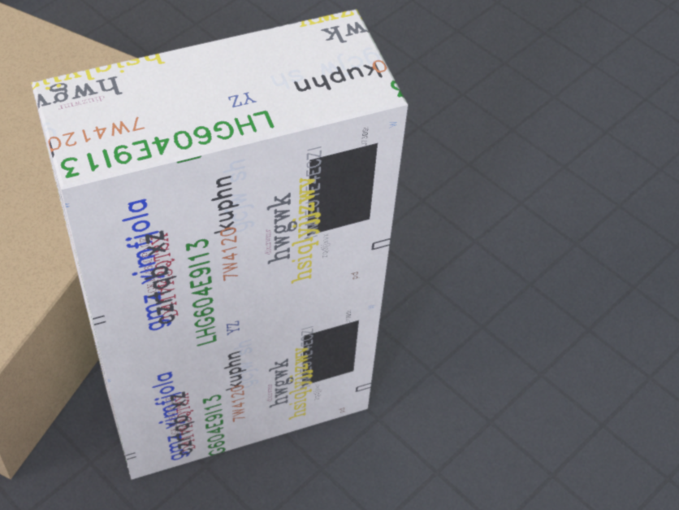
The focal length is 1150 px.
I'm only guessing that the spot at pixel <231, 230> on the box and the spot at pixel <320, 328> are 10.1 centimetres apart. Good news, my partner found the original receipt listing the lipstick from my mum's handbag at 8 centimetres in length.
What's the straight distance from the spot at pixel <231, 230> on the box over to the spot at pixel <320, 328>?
7.4 centimetres
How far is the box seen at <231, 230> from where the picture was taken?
33.3 centimetres
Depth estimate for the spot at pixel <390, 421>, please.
45.5 centimetres
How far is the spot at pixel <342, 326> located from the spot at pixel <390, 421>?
7.2 centimetres
